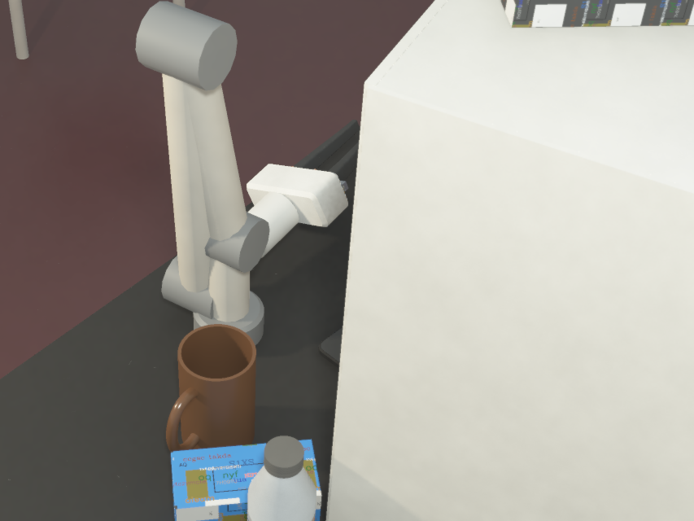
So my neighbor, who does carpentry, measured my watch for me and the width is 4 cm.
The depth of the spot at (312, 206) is 123 cm.
